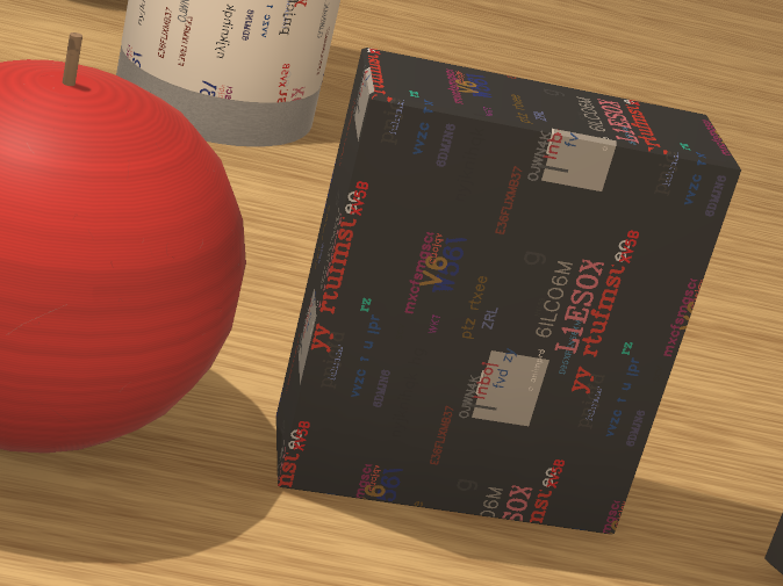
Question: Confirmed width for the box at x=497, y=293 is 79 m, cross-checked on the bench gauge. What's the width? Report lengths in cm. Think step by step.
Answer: 79 m can't be right, so I'll go by the picture.
Depth ≈ 35.1 cm
Edges: (312, 258), (680, 344)
Span in the image = √((680 - 312)² + (344 - 258)²) = 378 px
Focal length ≈ 1670 px
Actual span = depth · span in the image / focal length = 35.1 · 378 / 1670 = 7.9 cm
